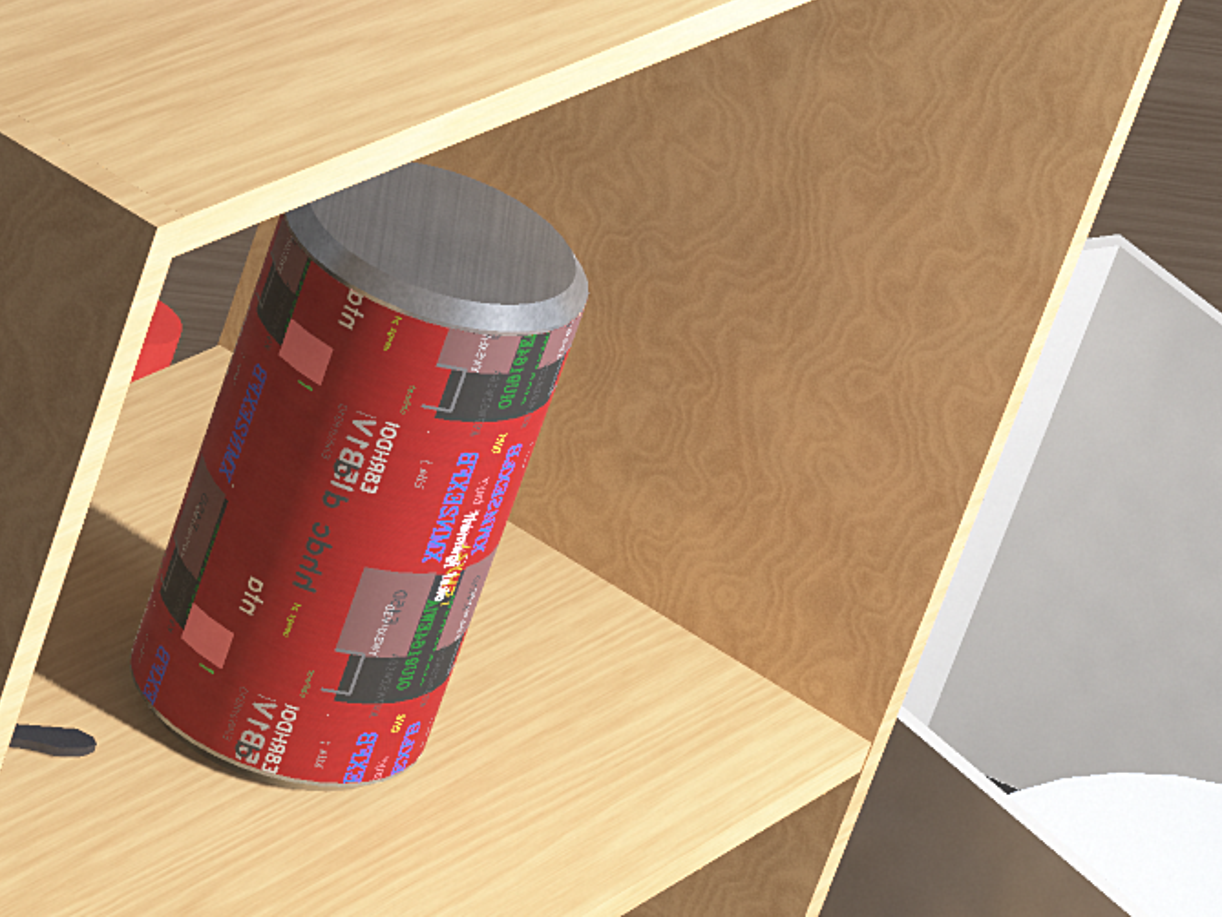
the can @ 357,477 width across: 7 cm
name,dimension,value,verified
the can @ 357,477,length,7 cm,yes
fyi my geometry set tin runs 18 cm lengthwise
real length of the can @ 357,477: 7 cm
